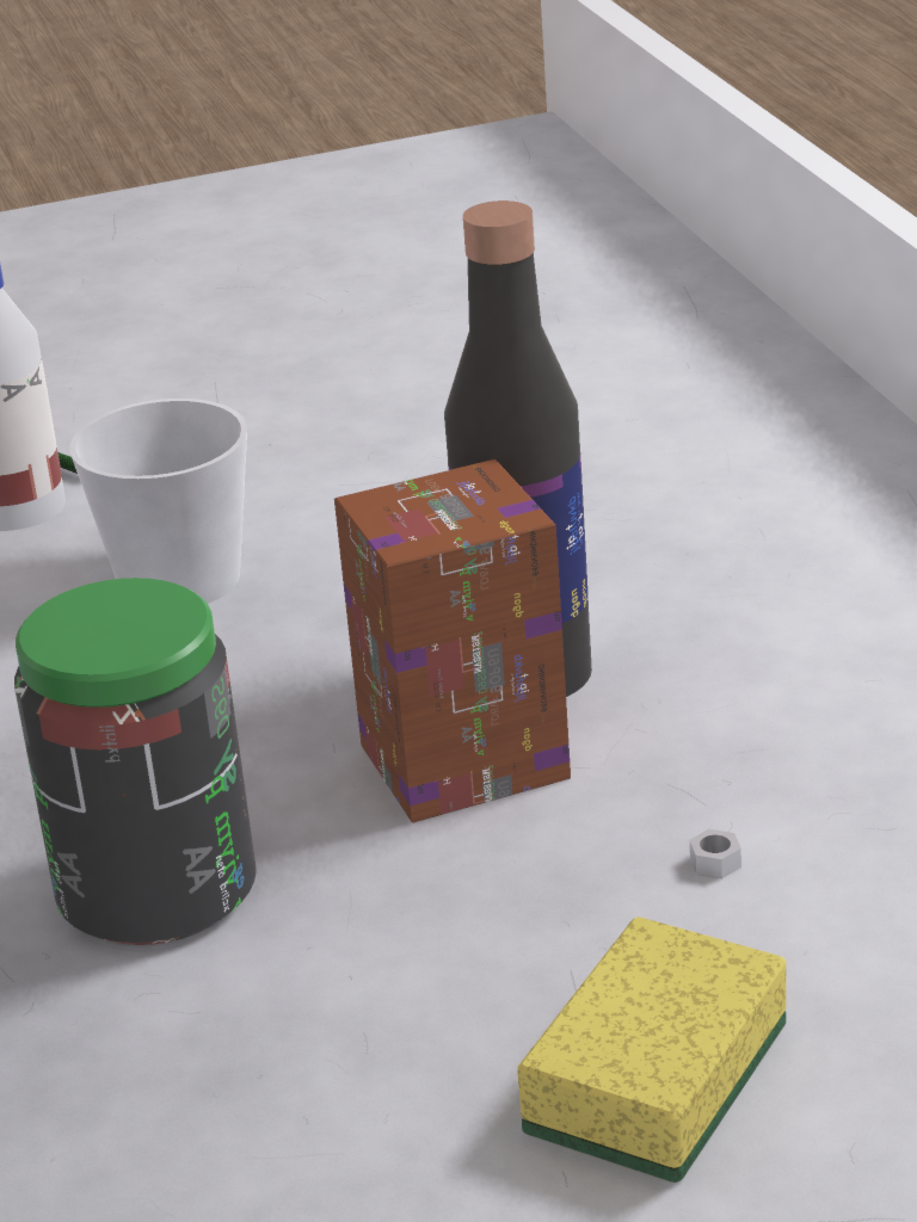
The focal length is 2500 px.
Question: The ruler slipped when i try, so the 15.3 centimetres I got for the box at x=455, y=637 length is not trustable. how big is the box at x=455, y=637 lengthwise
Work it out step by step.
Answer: Depth ~ 108.5 cm
Opposite edges: (440, 472), (477, 805)
Size in pixels = sqrt((477 - 440)**2 + (805 - 472)**2) = 335 px
Physical size = depth * size in pixels / focal length = 108.5 * 335 / 2500 = 14.5 cm
